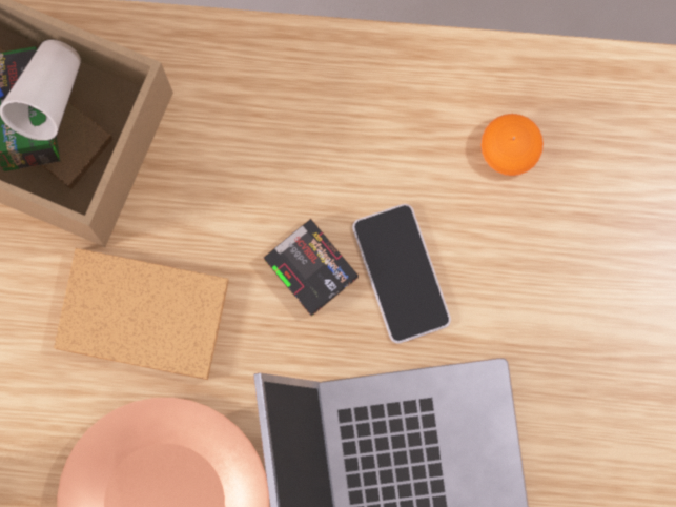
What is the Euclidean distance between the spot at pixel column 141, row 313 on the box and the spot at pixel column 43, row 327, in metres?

0.12

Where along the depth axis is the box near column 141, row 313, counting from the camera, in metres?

2.99

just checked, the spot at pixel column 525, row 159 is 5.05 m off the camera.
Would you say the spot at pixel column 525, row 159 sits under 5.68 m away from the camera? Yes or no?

yes

